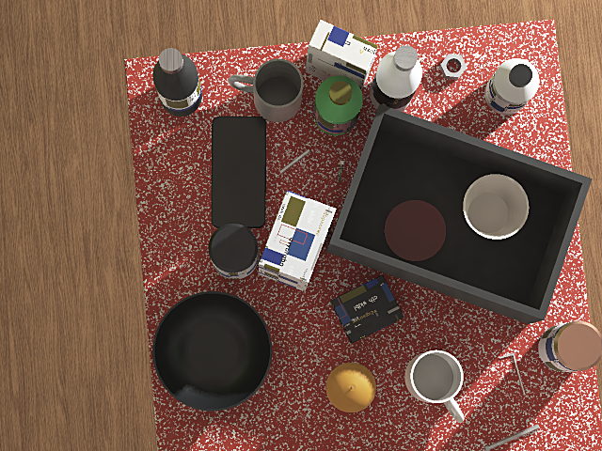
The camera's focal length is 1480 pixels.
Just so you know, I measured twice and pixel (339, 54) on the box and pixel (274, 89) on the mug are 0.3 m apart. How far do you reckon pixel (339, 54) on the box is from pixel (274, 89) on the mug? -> 0.3 m
